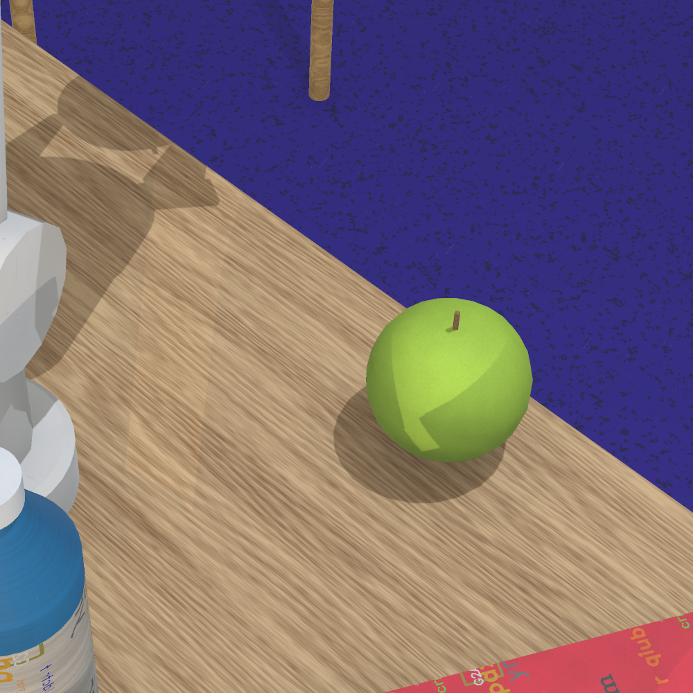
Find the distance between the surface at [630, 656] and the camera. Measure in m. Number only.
0.762

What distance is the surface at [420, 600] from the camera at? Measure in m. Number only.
0.803

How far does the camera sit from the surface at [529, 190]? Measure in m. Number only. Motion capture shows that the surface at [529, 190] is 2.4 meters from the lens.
2.4

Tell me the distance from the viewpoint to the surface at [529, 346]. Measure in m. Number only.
2.216

